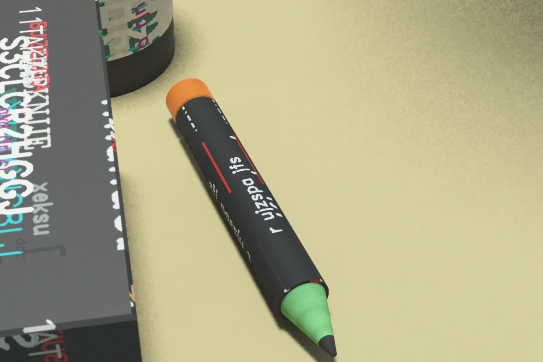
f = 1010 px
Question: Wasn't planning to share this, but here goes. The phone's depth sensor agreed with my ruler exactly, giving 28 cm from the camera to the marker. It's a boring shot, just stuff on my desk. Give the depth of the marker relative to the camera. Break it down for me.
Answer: Depth ≈ 28.0 cm (your figure)
Answer: 28.0 cm
